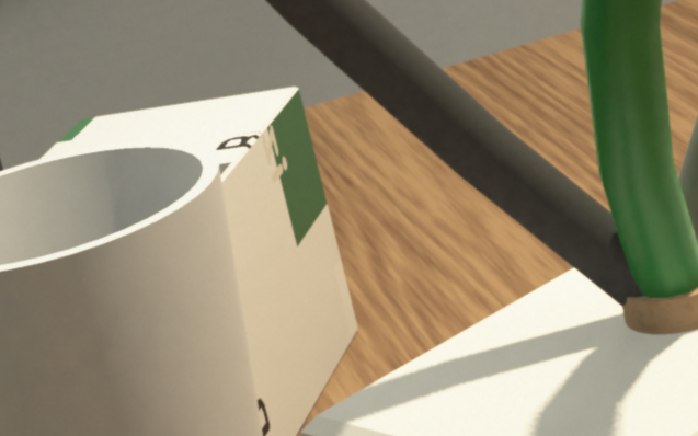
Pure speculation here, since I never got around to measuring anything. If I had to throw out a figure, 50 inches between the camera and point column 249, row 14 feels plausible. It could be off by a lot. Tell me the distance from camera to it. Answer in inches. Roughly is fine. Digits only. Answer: 167
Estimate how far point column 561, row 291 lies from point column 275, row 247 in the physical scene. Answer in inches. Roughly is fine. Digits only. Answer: 10
